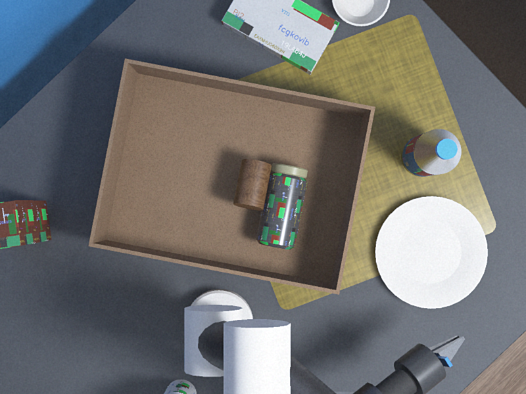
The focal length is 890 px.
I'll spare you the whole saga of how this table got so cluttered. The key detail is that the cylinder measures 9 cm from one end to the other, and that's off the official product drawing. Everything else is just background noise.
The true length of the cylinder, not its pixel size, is 9 cm.
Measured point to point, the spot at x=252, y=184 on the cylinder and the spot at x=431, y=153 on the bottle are 33 cm apart.
